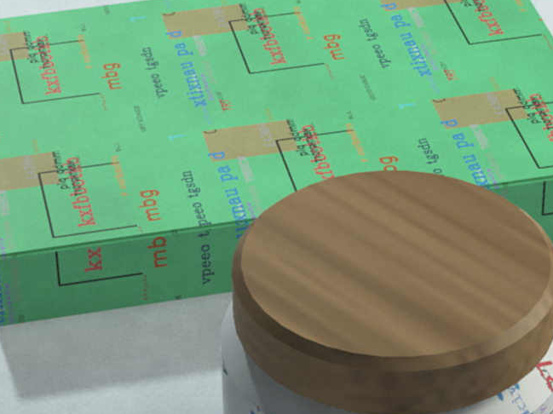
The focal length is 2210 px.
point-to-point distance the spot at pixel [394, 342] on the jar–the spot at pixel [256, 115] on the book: 25 cm.
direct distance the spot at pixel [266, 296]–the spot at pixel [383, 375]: 3 cm.
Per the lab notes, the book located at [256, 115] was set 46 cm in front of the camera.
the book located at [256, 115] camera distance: 46 cm.
